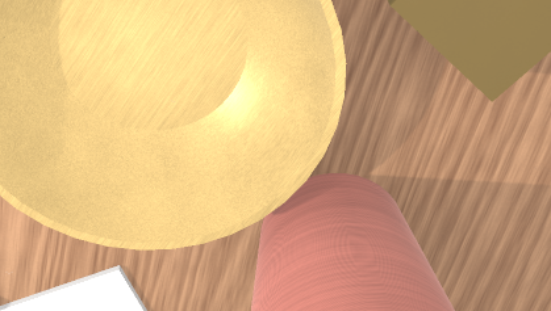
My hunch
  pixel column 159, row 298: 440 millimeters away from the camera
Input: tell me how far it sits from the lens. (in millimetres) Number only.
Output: 323
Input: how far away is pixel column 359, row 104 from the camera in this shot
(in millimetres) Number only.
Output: 284
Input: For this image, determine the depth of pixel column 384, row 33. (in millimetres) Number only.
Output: 271
